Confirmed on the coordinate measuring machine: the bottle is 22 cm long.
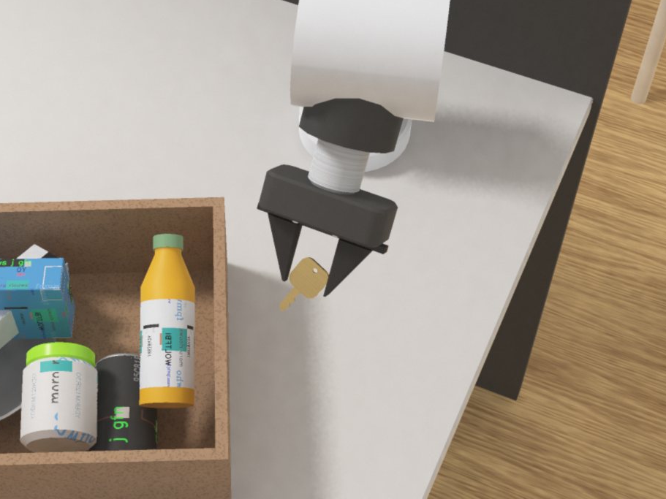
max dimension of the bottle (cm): 22
